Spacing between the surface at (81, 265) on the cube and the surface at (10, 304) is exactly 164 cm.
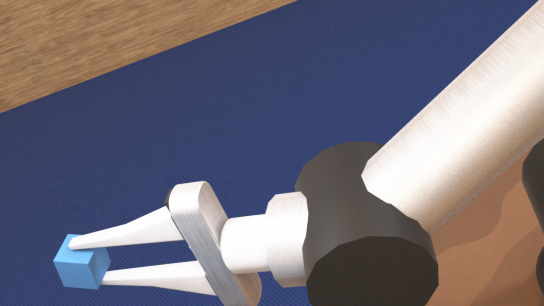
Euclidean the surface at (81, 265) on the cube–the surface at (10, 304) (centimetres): 164
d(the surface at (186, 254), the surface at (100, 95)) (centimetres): 91
